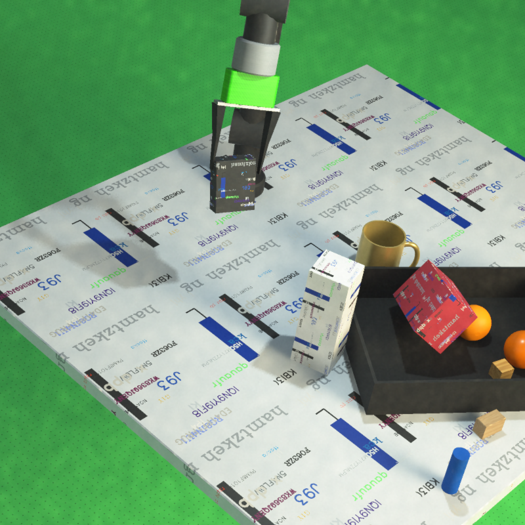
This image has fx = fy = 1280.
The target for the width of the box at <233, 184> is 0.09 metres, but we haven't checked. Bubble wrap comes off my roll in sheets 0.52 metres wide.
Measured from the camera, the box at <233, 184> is 2.17 metres away.
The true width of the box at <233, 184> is 0.08 metres.
